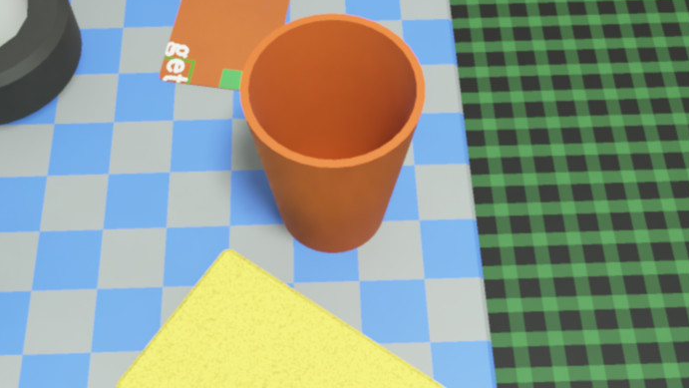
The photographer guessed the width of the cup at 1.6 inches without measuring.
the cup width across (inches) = 2.5
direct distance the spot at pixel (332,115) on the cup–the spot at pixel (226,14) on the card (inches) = 4.1
